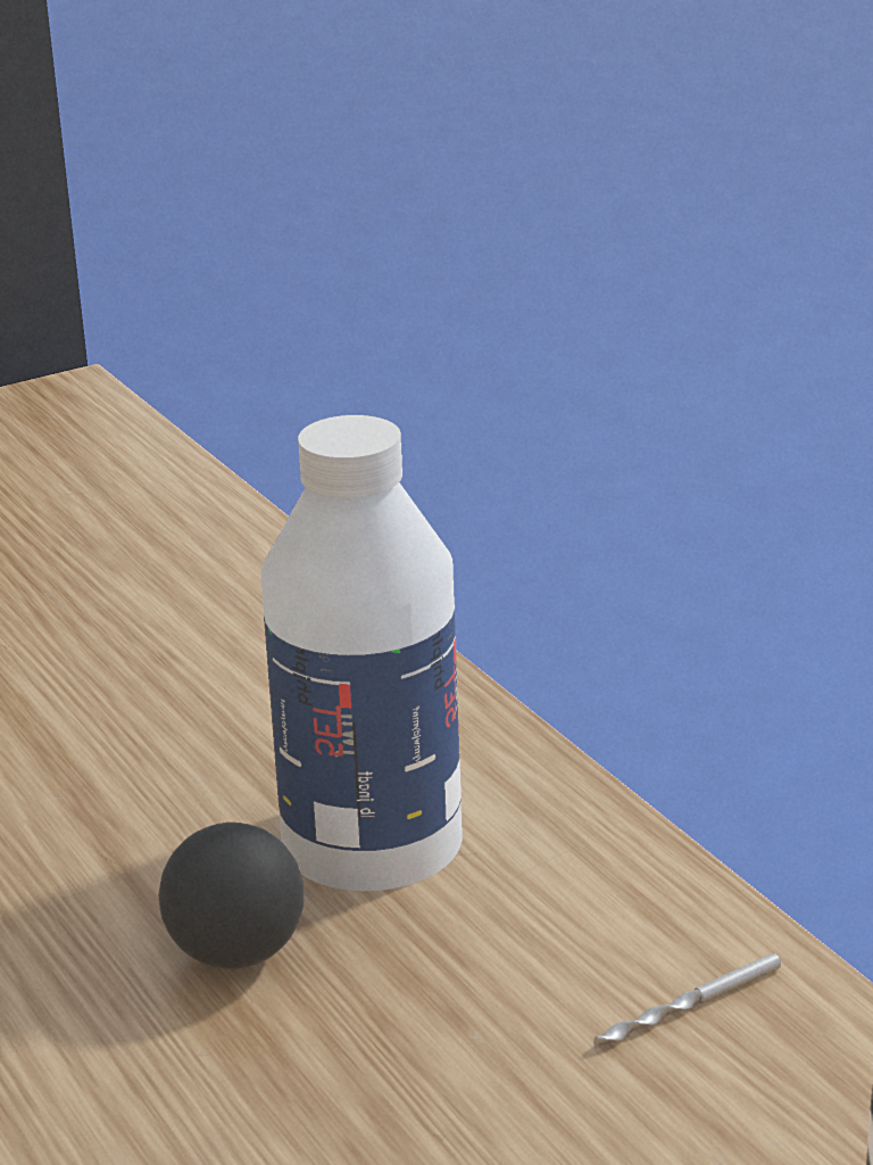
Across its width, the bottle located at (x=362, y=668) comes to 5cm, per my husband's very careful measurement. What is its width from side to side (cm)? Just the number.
5

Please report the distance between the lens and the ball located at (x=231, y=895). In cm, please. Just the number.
58

